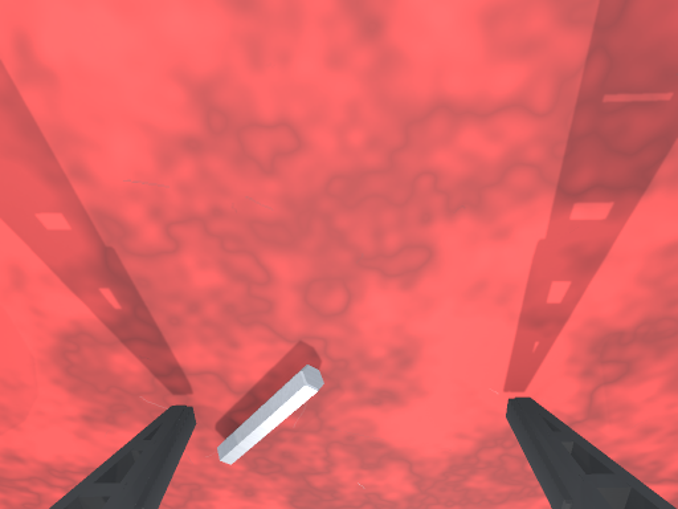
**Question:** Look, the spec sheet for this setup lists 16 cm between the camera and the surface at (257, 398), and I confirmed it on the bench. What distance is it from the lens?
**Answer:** Depth: 16 cm.

